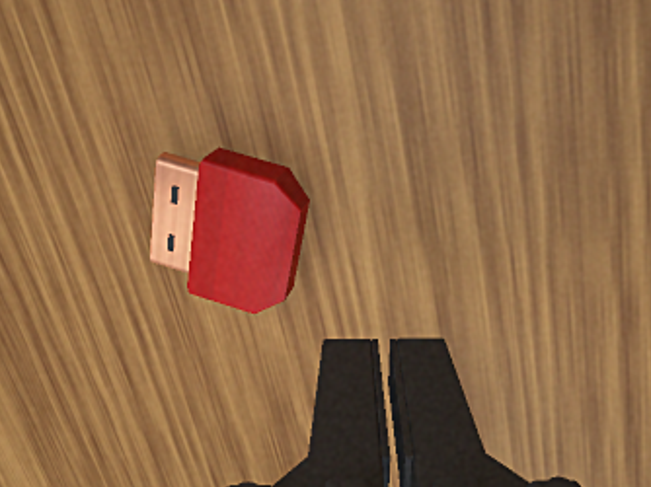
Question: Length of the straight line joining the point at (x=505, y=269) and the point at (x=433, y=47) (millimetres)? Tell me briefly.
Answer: Estimated: 48mm.

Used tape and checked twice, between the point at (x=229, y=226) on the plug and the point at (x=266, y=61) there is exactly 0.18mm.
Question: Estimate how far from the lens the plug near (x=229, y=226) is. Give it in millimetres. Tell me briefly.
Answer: About 142mm.

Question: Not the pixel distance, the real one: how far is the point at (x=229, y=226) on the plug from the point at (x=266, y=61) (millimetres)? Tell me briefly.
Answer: About 35mm, going by the photo. Is 0.18mm a typo?

